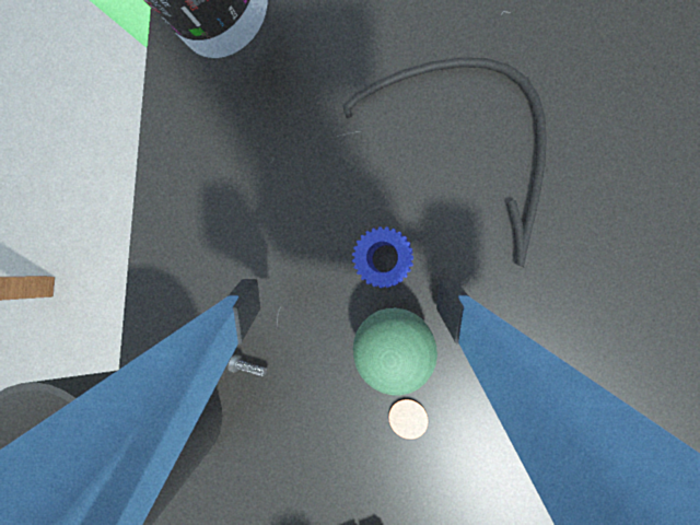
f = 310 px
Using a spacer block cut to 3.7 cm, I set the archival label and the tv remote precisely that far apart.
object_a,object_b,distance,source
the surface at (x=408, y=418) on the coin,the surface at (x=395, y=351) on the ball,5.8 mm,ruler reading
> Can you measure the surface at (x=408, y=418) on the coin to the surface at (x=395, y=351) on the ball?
I think there's been a mix-up: it looks like 5.8 cm, not 5.8 mm.
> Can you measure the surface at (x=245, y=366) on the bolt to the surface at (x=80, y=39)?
187.1 cm
